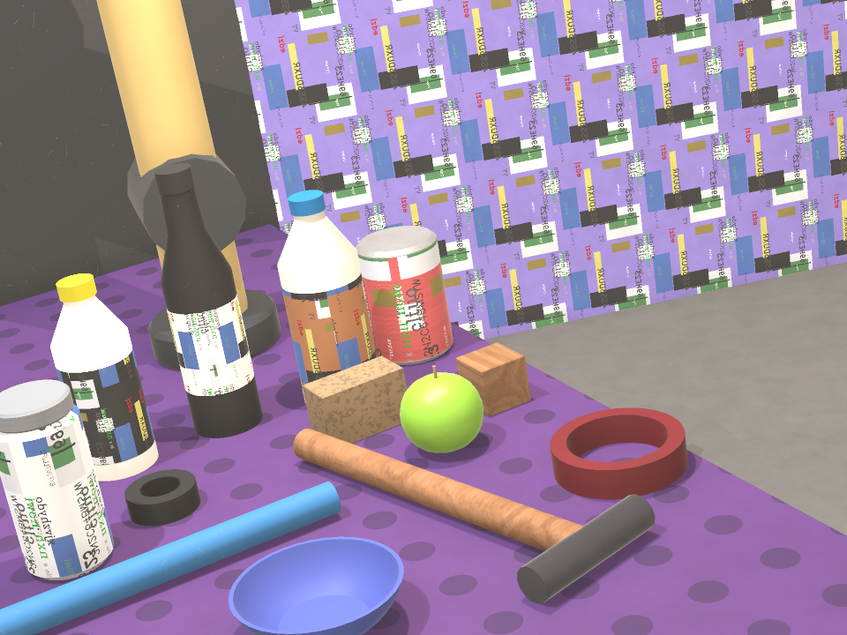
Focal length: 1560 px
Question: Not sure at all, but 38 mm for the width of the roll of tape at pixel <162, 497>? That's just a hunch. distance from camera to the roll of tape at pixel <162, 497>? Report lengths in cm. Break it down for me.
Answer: Actual size: about 5.5 cm
Edge pixels: (127, 506), (198, 488)
Apparent size = sqrt((198 - 127)^2 + (506 - 488)^2) = 73 px
Distance = focal length * actual size / apparent size = 1560 * 5.5 / 73 = 117.5 cm
